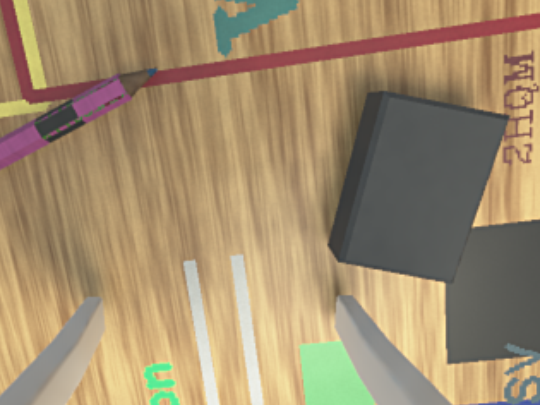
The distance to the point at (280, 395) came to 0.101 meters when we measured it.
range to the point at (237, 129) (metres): 0.086
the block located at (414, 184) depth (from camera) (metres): 0.079
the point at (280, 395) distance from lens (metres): 0.101
